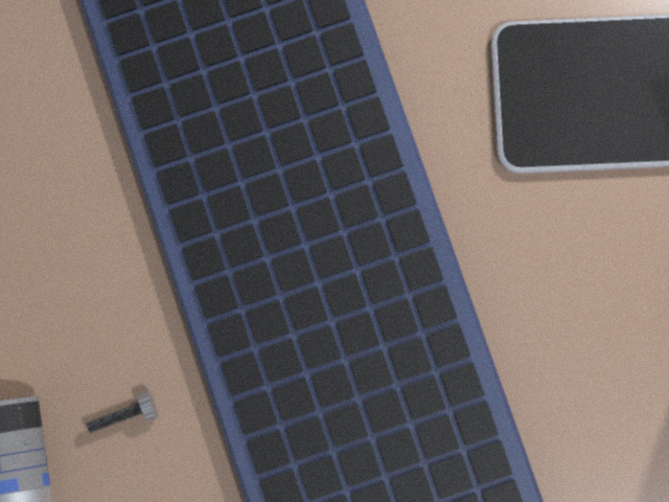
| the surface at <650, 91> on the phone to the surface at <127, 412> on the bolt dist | 0.292 m |
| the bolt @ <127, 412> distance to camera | 0.626 m |
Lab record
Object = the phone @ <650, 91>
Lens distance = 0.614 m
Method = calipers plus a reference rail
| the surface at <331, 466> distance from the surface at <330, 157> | 0.139 m |
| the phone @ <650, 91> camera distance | 0.614 m |
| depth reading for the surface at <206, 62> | 0.612 m |
